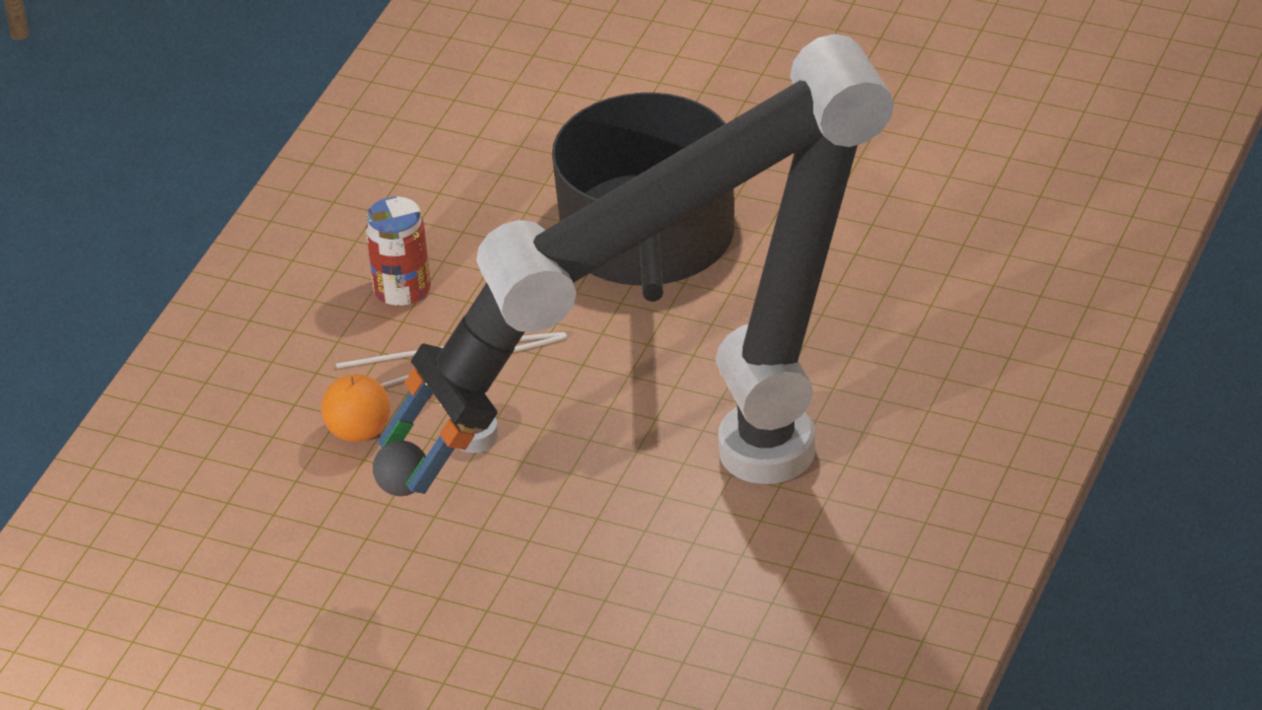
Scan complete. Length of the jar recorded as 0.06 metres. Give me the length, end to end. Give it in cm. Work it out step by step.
True size = 6.0 cm (your figure)
Answer: 6.0 cm
